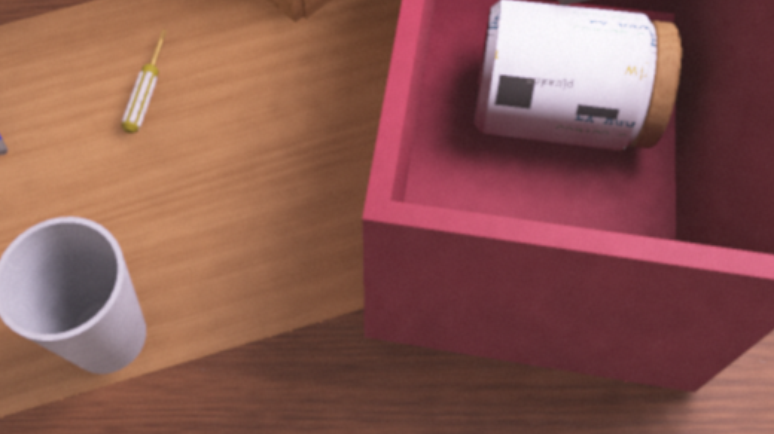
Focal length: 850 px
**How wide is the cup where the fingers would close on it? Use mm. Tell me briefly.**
Close to 70 mm.

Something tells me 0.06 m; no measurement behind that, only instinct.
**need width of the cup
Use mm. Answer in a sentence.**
I'd estimate 70 mm.

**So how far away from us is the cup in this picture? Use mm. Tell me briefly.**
Roughly 538 mm.

